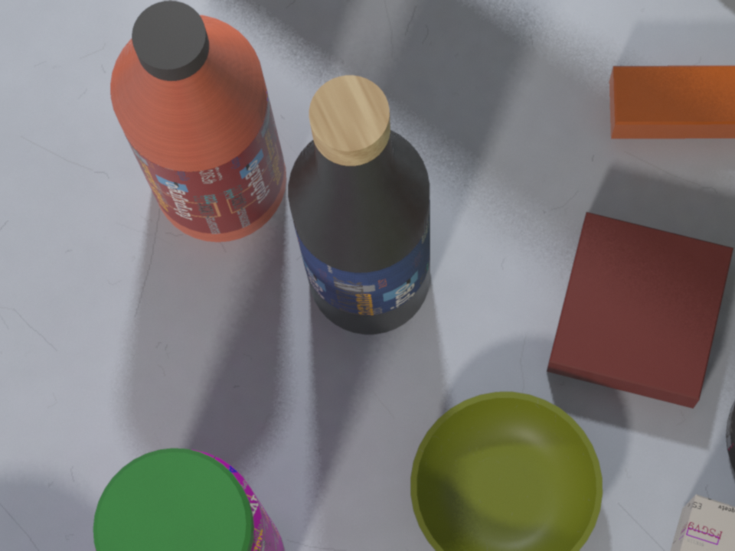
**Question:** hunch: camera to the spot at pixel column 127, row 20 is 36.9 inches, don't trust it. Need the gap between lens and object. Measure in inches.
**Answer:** 37 inches

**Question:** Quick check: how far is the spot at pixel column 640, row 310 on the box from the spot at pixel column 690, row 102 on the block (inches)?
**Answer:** 4.3 inches

